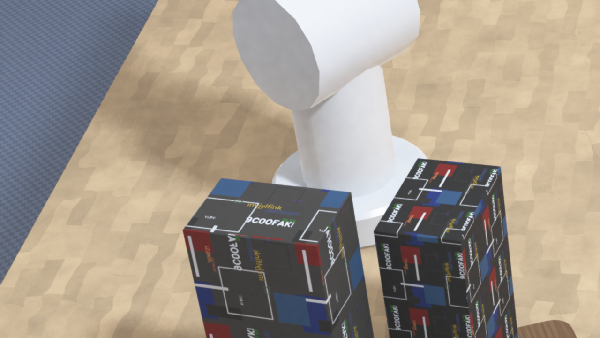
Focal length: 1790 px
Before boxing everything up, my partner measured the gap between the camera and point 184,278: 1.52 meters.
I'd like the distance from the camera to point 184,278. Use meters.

1.52 meters

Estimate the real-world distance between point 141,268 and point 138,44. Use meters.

0.41 meters

